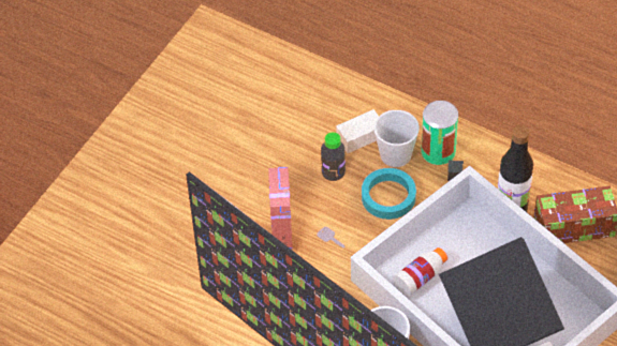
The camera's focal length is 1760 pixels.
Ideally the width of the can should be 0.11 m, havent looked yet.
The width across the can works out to 0.06 m.
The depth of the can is 3.27 m.
